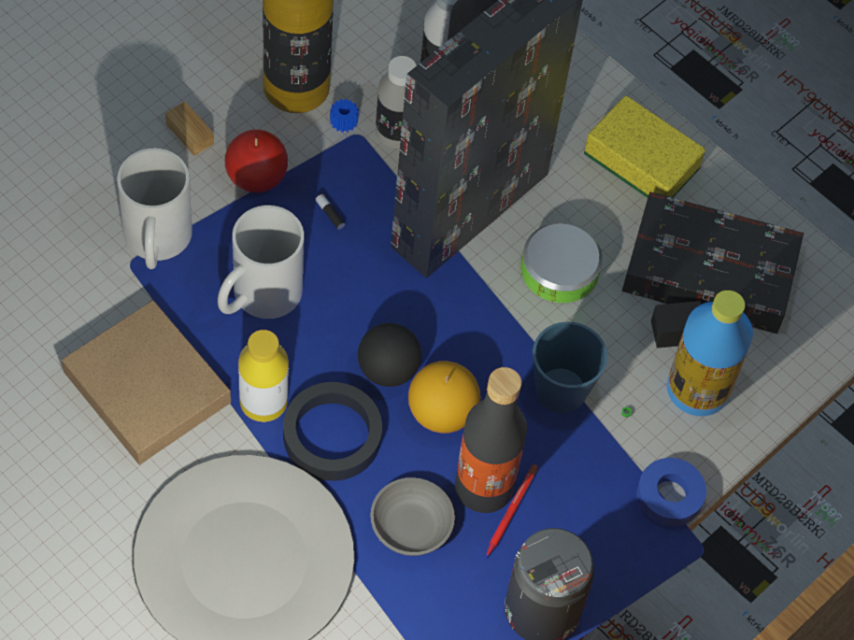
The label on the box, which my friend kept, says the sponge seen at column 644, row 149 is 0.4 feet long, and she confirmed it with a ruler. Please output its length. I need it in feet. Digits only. 0.4
